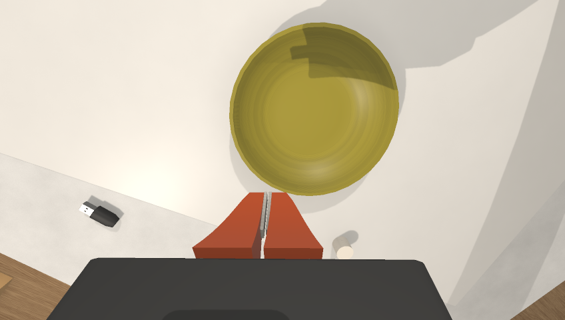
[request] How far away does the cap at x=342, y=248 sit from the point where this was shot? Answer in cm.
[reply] 27.2 cm.
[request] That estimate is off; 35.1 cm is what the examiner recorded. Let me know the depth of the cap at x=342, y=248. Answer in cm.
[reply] 35.1 cm.
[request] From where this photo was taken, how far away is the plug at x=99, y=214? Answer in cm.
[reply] 31 cm.
